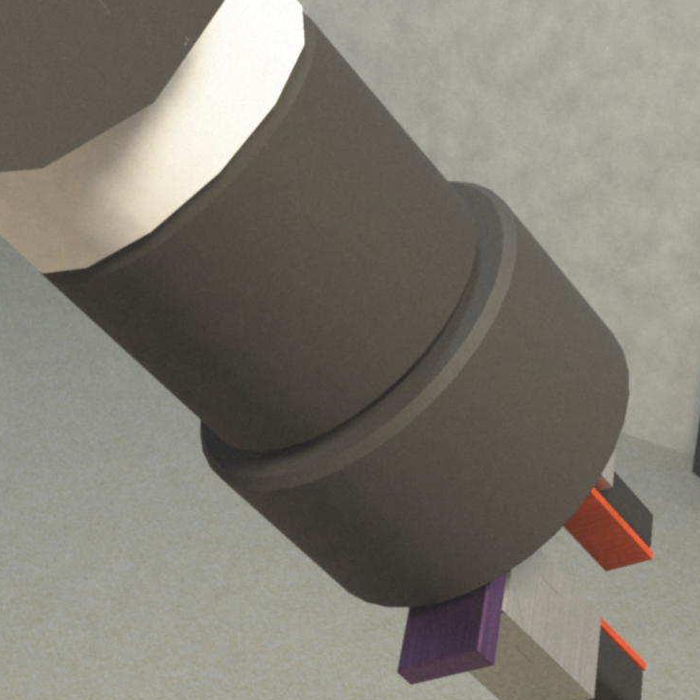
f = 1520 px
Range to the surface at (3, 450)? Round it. 260 cm
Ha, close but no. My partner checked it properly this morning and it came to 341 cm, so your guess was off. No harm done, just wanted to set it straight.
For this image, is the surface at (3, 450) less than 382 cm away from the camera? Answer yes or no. Yes
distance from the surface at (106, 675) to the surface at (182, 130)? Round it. 235 cm
